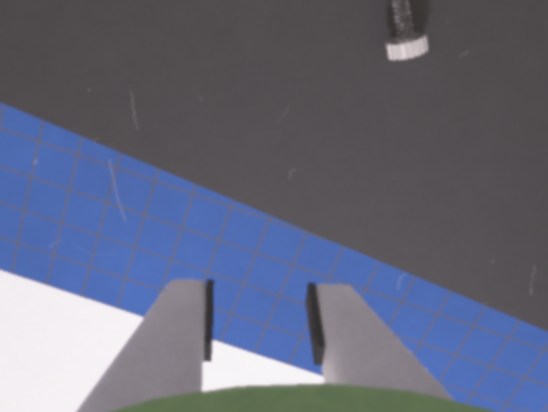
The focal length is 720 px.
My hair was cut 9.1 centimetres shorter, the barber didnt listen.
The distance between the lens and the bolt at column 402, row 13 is 26 centimetres.
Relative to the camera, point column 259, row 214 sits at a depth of 30.6 centimetres.
